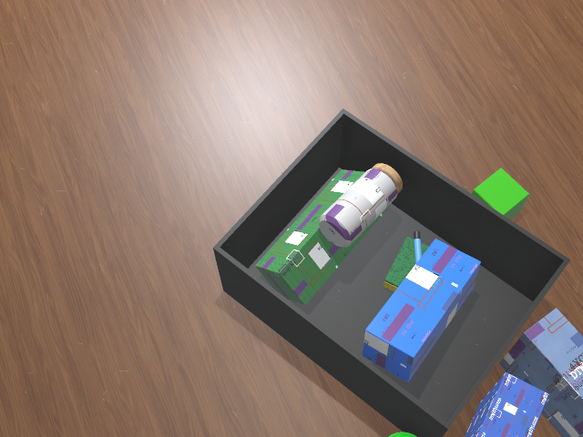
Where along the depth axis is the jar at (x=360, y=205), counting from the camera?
Approximately 1.187 metres
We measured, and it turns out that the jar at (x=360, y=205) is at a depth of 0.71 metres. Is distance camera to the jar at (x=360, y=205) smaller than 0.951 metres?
Yep
